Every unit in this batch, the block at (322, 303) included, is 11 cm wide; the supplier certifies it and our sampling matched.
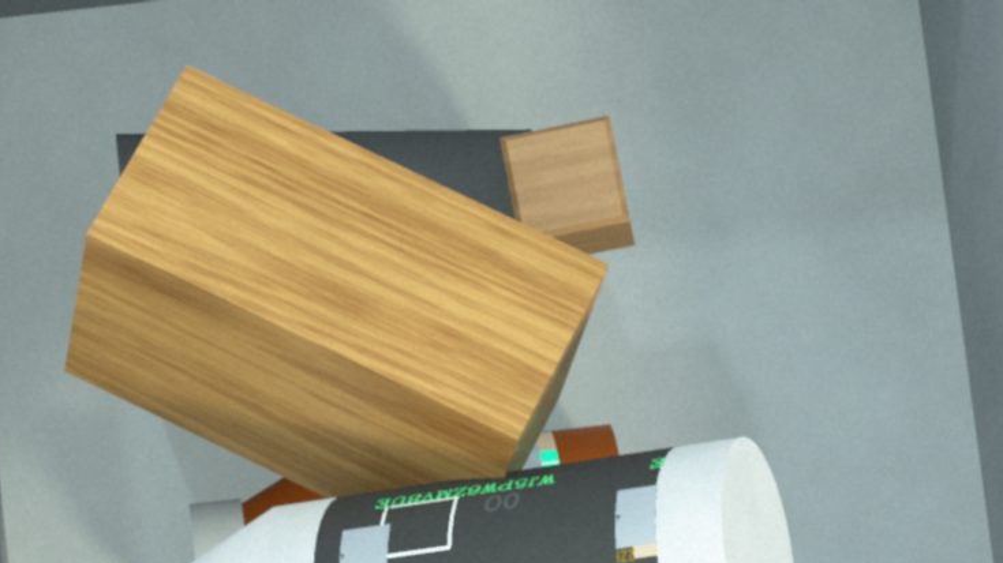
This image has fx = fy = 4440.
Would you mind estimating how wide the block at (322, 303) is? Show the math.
Real span = 11.0 cm, as given
No estimate is needed, so the answer is 11.0 cm.
